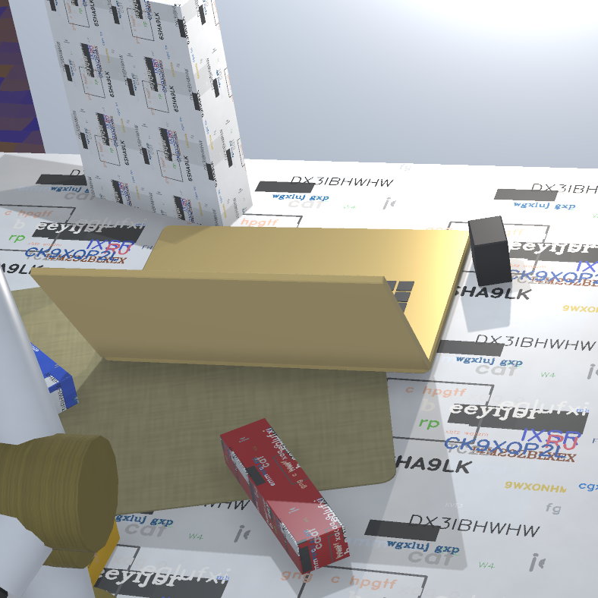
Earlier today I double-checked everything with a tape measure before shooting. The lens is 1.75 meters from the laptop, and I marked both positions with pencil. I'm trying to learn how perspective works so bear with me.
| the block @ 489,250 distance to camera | 1.89 meters |
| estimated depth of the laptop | 1.75 meters |
